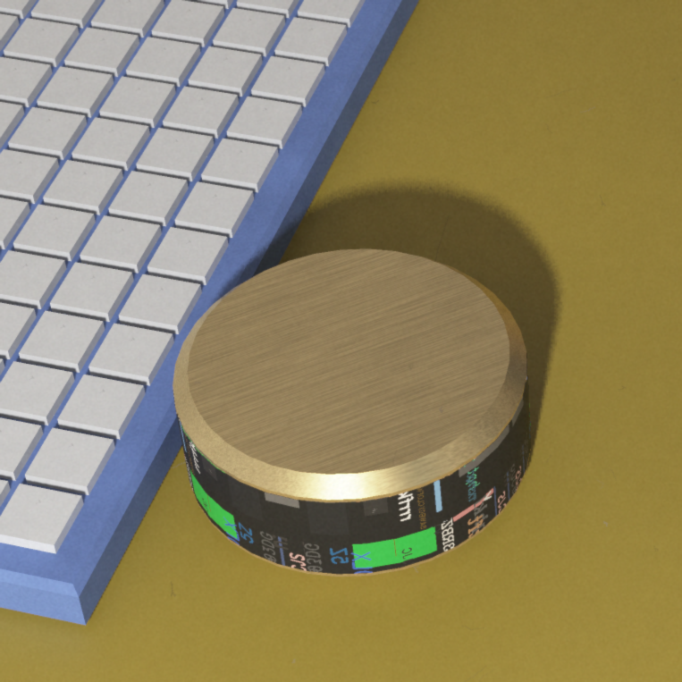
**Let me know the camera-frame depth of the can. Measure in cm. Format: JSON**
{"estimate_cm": 56.8}

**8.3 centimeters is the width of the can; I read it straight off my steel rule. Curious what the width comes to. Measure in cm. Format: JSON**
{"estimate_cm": 8.3}

